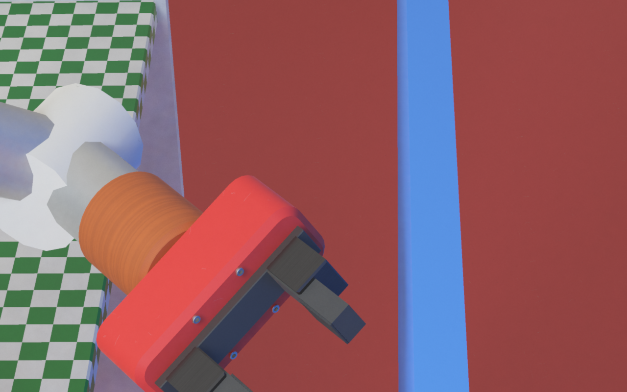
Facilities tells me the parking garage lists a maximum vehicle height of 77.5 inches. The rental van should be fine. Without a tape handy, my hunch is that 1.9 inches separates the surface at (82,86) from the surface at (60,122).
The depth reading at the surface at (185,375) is 41 inches.
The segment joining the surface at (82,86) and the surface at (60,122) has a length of 1.5 inches.
